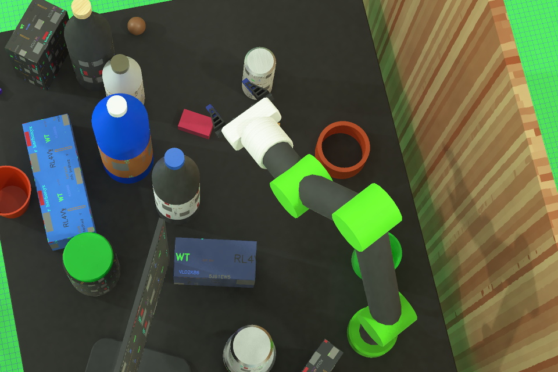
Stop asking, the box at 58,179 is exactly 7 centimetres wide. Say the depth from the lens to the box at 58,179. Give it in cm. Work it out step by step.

Actual span = 7.0 cm (as stated)
Edges: (36, 187), (83, 176)
Span in the image = sqrt((83 - 36)**2 + (187 - 176)**2) = 48 px
Focal length ~ 1280 px
Distance = focal length * actual span / span in the image = 1280 * 7.0 / 48 = 186.7 cm
